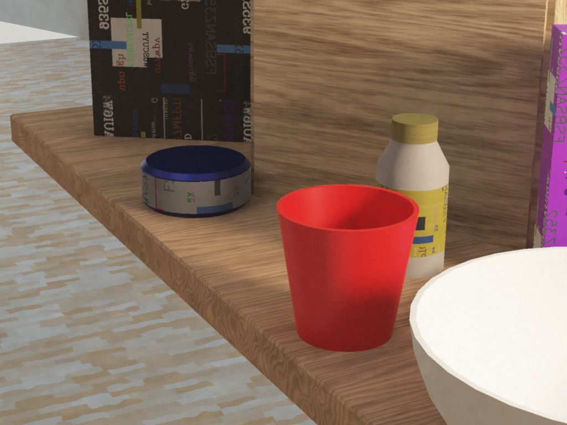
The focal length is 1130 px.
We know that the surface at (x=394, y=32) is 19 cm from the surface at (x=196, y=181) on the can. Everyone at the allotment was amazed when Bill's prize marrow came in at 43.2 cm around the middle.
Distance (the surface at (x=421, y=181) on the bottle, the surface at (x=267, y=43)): 20.6 cm
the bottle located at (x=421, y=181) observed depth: 75.7 cm
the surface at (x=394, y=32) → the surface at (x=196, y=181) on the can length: 19 cm
